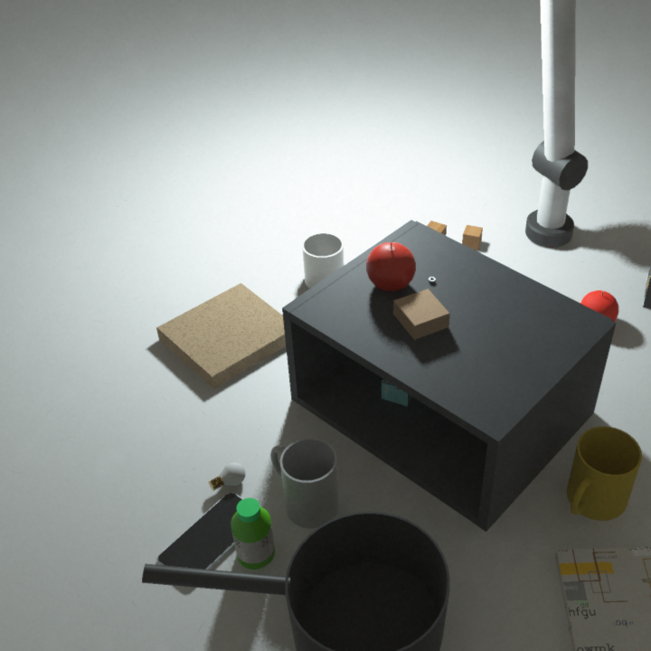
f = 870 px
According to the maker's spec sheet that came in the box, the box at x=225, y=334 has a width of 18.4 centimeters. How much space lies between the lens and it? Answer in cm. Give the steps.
Actual size = 18.4 cm (your figure)
Endpoints: (181, 360), (272, 308)
Size in the image = sqrt((272 - 181)^2 + (360 - 308)^2) = 105 px
Depth = focal length * actual size / size in the image = 870 * 18.4 / 105 = 152.5 cm
